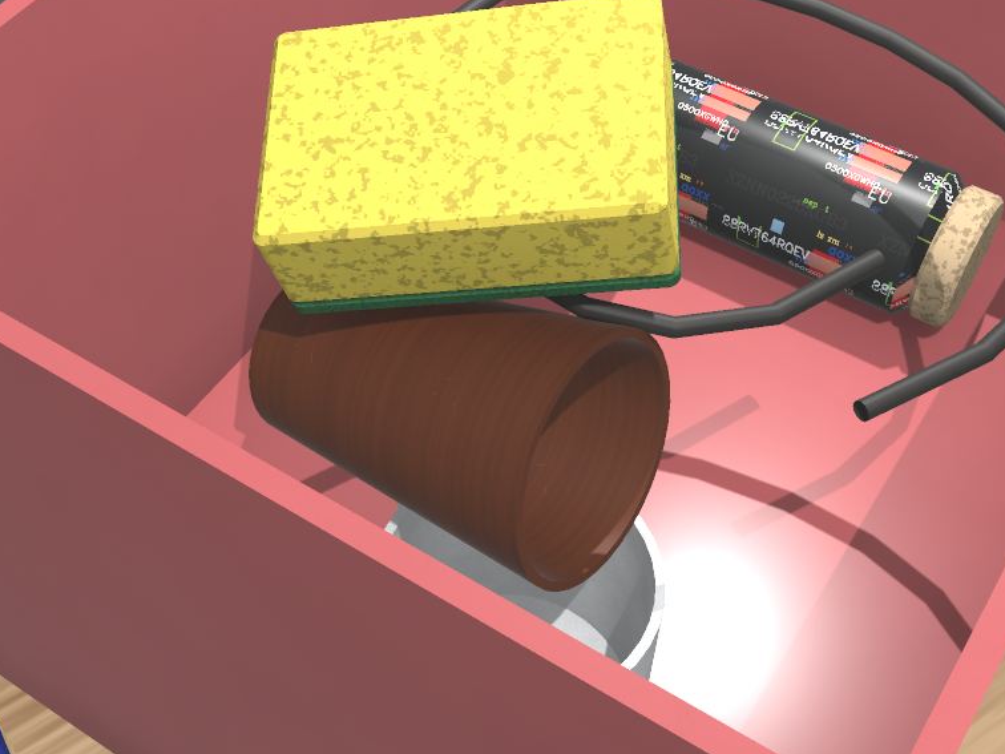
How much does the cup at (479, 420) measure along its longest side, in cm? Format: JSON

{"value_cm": 10.4}

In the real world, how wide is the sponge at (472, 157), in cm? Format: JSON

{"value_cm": 11.1}

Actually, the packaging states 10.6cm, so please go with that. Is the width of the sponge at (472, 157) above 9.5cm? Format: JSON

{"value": true}

